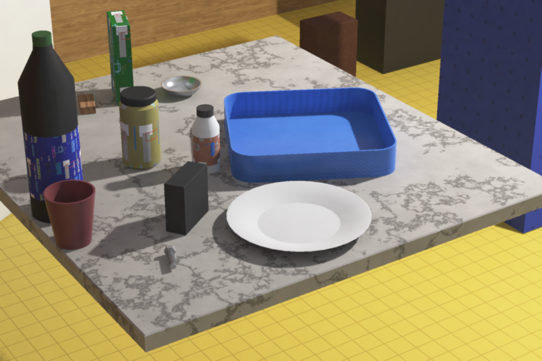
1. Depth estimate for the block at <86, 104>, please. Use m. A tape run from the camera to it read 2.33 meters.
2.33 meters
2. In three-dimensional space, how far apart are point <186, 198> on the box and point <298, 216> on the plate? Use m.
0.2 meters
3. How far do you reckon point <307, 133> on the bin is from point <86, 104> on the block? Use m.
0.44 meters
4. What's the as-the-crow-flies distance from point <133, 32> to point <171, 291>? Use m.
3.09 meters
